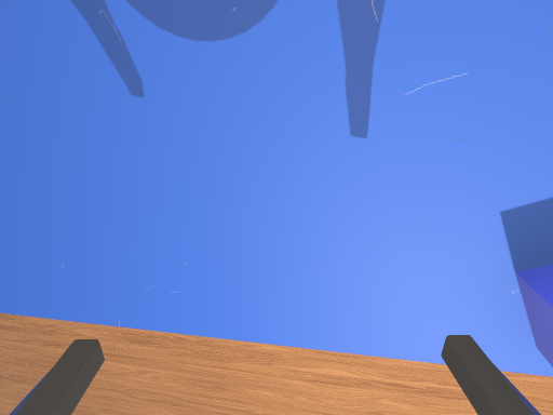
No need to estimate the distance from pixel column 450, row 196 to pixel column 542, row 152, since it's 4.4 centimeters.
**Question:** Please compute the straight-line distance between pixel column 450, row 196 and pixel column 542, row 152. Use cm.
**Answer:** 4.4 centimeters

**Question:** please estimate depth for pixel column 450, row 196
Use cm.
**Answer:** 15.8 centimeters

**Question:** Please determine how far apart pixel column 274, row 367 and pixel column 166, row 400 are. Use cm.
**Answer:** 67.2 centimeters

